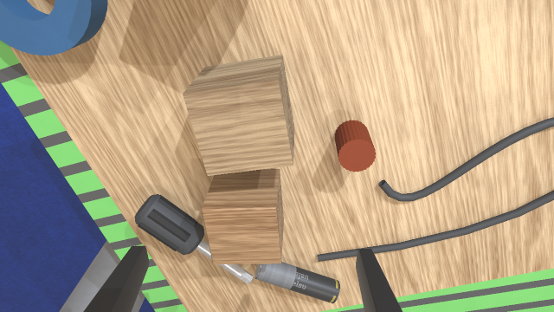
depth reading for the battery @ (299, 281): 28.3 centimeters
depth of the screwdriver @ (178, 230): 25.6 centimeters
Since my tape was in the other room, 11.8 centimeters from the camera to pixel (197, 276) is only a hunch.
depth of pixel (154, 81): 23 centimeters
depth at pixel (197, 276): 31 centimeters
